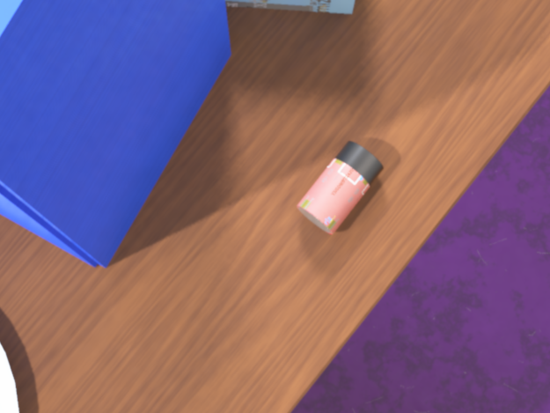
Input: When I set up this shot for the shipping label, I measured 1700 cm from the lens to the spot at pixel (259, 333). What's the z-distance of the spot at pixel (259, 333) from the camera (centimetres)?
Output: That 1700 cm doesn't fit this picture. I'd estimate 88.2 cm.
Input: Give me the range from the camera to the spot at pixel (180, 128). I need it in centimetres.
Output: About 87.9 cm.
